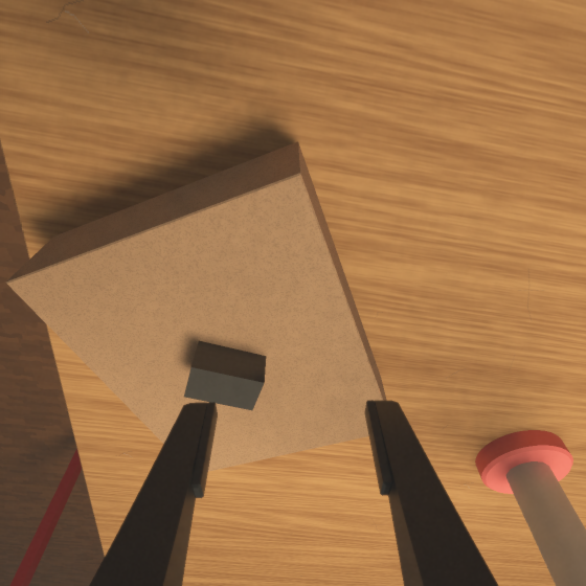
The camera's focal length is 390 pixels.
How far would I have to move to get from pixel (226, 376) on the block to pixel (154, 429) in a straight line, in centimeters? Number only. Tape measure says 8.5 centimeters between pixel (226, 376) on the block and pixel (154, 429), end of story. 8.5
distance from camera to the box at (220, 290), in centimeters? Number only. 17.2
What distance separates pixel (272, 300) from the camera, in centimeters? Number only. 17.5
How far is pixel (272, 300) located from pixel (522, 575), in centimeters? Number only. 54.9
